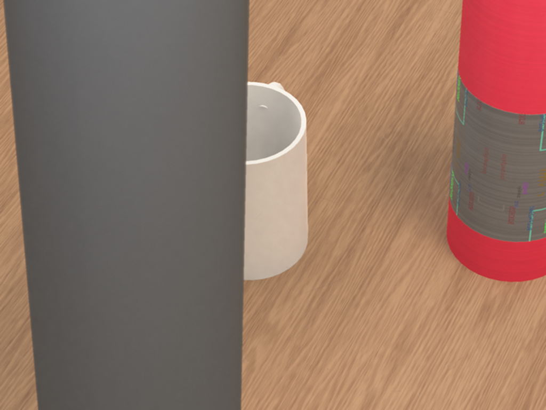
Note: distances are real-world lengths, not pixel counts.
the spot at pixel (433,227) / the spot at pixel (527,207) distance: 10.6 cm.
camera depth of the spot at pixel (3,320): 114.3 cm.
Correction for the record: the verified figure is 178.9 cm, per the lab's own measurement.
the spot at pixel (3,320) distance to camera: 178.9 cm.
